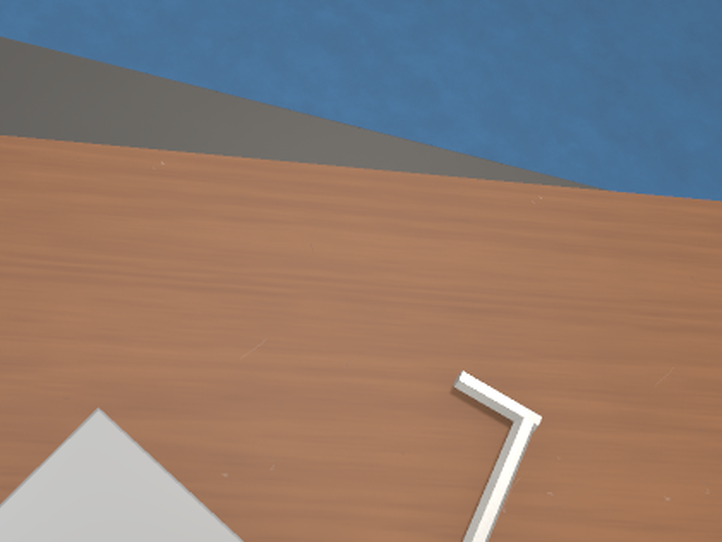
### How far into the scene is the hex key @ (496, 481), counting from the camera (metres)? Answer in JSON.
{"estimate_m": 0.277}

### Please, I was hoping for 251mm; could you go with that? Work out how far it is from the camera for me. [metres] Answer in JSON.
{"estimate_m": 0.277}

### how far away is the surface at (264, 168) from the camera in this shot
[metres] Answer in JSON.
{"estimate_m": 0.315}

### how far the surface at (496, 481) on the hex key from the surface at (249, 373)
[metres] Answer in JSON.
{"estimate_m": 0.088}

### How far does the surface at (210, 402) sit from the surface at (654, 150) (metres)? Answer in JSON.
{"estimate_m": 1.134}

